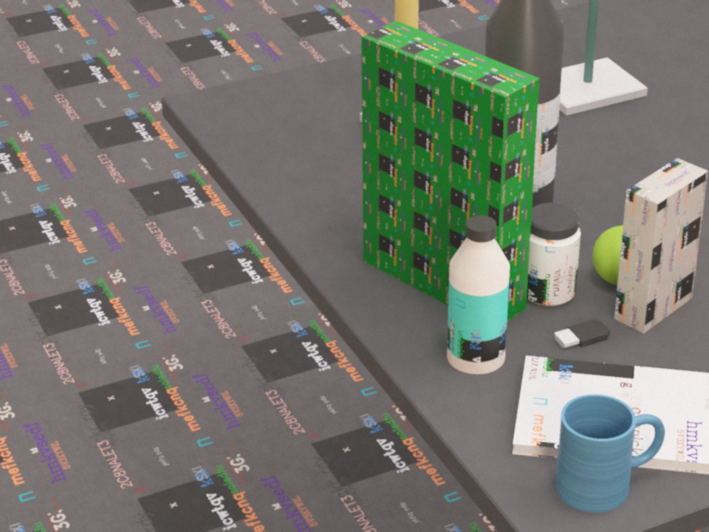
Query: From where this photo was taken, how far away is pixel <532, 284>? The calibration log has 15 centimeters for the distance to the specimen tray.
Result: Approximately 180 centimeters.
